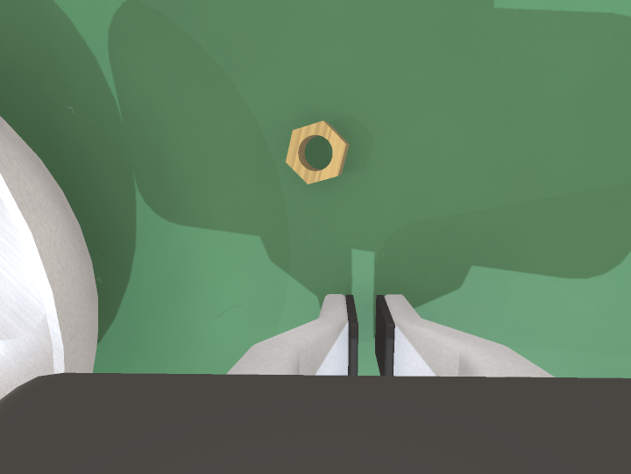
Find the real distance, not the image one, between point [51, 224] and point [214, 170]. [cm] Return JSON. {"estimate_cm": 5}
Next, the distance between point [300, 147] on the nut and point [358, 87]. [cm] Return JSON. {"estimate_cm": 2.4}
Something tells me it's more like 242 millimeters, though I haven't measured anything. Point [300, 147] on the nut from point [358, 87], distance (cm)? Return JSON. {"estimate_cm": 2.4}
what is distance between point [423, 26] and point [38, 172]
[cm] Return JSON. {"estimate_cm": 11}
